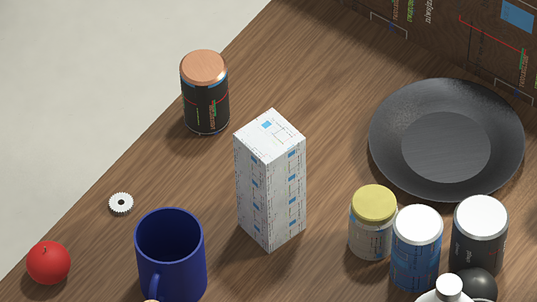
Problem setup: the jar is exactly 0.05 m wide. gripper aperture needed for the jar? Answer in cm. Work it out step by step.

Actual span: about 5.0 cm (your figure)
No estimate is needed, so the answer is 5.0 cm.
